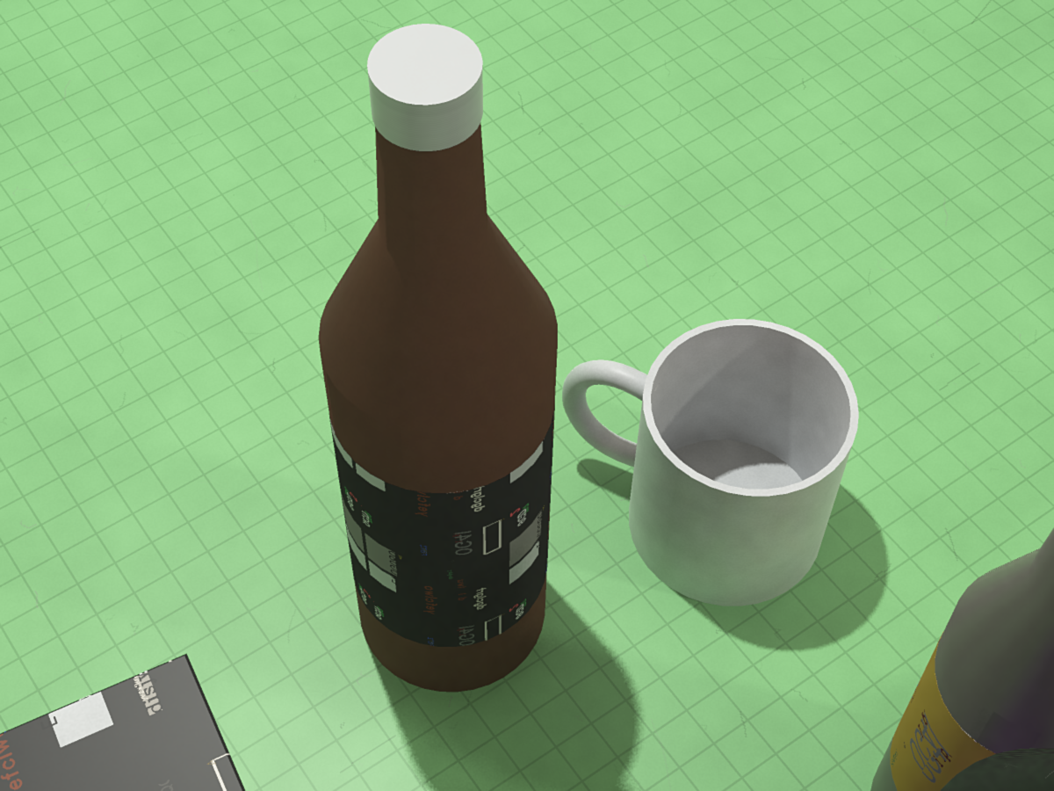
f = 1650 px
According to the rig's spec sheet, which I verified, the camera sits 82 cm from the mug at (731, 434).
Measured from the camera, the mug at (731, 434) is 82 cm away.
